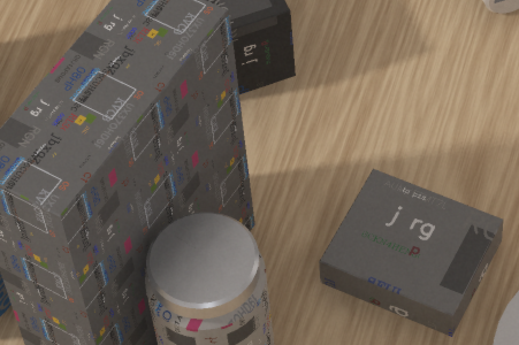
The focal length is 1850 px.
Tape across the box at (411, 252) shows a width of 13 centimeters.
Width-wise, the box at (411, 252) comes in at 13 centimeters.
